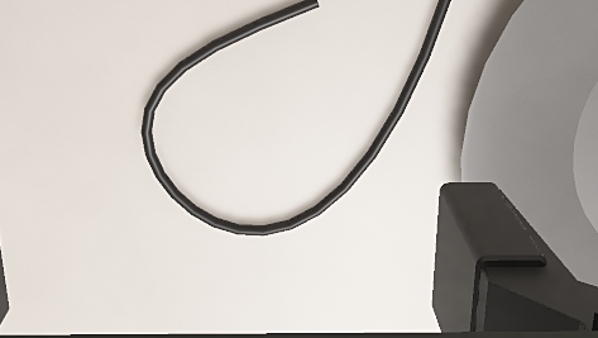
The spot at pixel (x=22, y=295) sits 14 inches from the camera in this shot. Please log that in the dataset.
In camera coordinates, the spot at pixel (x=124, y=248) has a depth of 14 inches.
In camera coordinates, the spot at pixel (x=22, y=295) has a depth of 14 inches.
